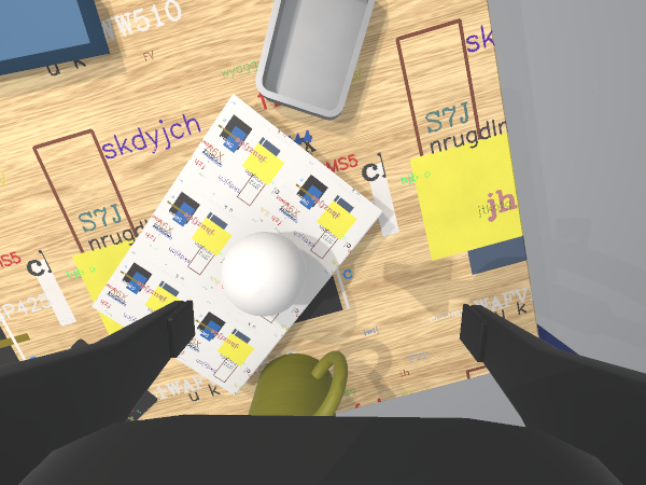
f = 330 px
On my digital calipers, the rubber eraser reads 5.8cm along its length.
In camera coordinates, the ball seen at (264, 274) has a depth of 19.6cm.
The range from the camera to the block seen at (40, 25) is 21.4cm.
